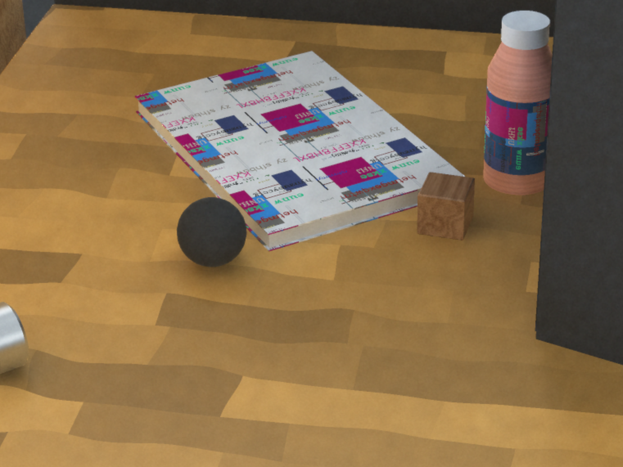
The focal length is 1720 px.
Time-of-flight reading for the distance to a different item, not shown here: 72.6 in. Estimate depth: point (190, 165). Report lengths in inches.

45.7 in

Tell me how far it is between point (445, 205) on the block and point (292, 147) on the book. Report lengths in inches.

5.4 in

